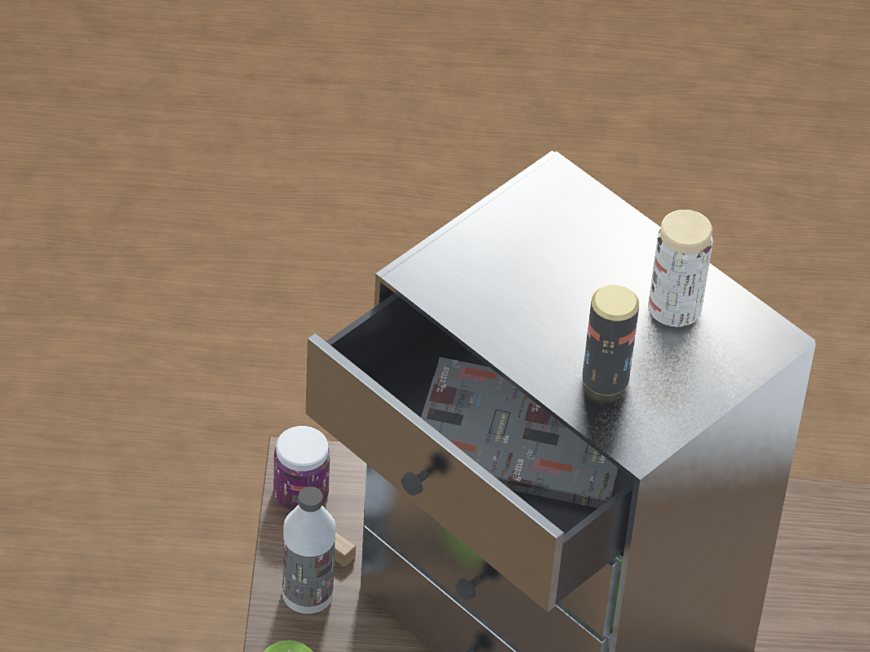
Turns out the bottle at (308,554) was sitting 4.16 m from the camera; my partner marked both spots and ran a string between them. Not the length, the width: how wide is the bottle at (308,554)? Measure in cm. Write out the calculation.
Distance from the camera ≈ 416.0 cm (your figure)
Edges: (283, 549), (333, 550)
Size in the image = √((333 − 283)² + (550 − 549)²) = 50 px
Focal length ≈ 3320 px
Actual size = distance from the camera × size in the image / focal length = 416.0 × 50 / 3320 = 6.3 cm
